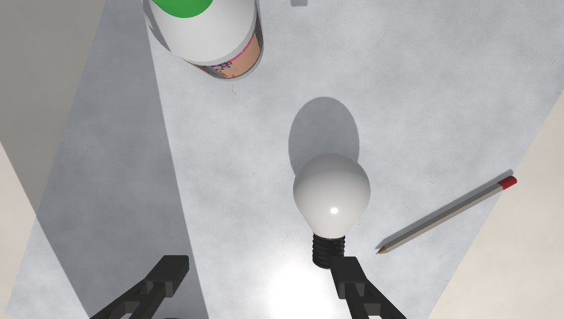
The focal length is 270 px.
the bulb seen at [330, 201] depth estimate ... 18.2 centimeters
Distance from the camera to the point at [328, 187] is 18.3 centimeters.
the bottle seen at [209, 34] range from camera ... 13 centimeters
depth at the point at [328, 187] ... 18.3 centimeters
